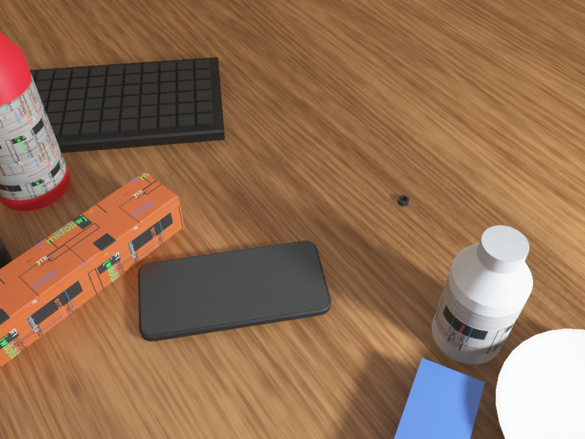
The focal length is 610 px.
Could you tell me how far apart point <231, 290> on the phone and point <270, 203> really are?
around 10.8 centimetres
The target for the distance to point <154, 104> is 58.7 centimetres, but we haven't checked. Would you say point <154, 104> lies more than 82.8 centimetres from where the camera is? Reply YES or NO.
NO
